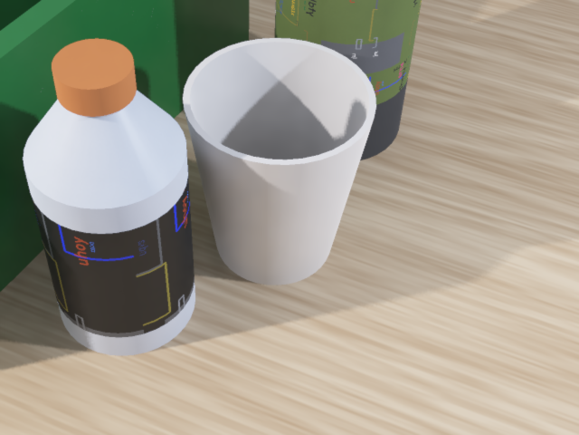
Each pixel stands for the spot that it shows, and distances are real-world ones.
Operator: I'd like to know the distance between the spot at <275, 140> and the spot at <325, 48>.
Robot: 2.4in.
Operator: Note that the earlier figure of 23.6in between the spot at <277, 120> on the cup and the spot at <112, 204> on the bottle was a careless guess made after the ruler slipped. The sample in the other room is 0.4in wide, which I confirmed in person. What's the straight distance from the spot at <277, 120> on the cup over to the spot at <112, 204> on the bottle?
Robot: 5.2in.
